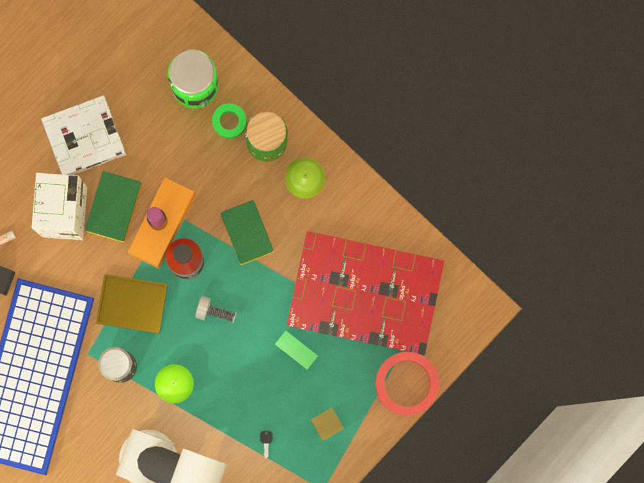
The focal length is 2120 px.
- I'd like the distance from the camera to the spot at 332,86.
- 4.45 metres
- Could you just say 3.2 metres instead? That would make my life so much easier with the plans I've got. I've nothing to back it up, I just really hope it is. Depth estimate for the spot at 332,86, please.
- 4.45 metres
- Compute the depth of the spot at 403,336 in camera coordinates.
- 3.5 metres
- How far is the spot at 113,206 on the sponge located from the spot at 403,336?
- 0.52 metres
